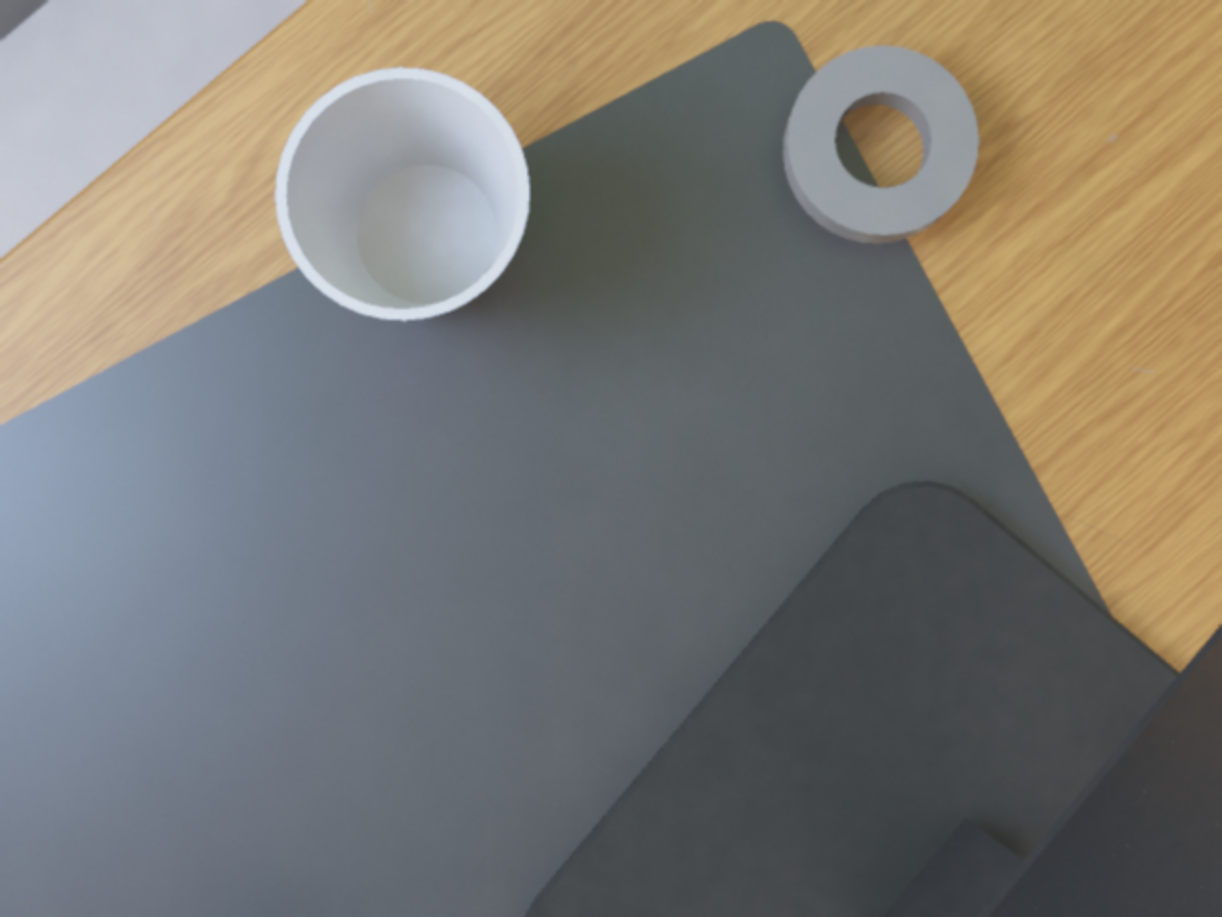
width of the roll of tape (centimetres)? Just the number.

6.5

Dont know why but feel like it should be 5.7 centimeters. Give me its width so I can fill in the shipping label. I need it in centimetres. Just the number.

6.5

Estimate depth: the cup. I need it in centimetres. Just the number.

71

